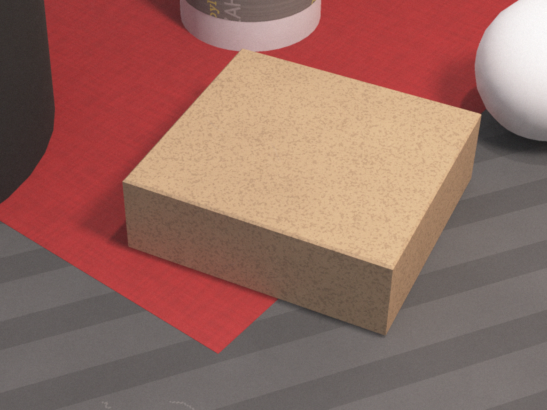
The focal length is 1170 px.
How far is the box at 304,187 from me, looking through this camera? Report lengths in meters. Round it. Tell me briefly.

0.39 metres.

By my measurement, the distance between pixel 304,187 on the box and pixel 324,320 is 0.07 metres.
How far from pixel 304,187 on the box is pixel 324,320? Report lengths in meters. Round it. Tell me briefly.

I get 0.07 metres.

